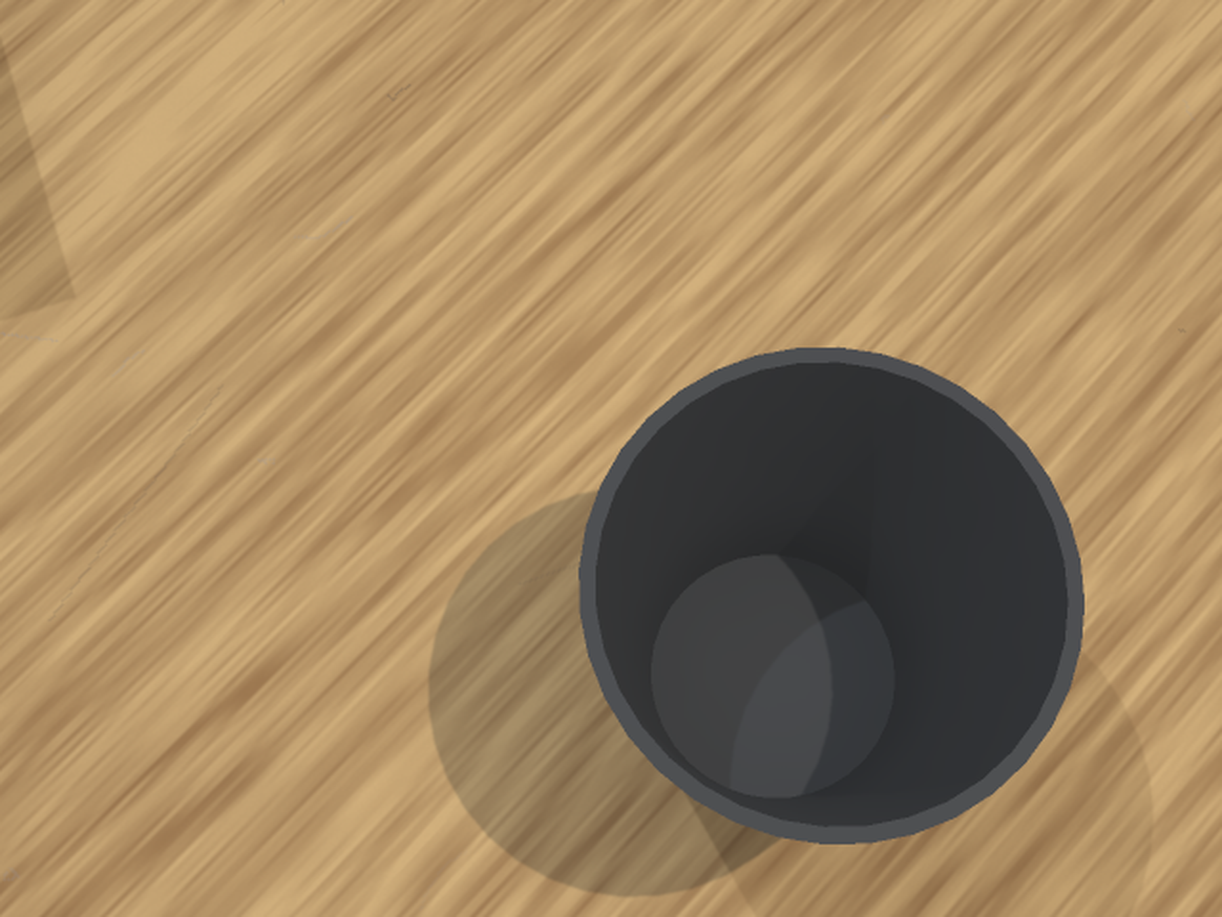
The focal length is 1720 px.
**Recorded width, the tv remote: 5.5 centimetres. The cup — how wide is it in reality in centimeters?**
9 cm

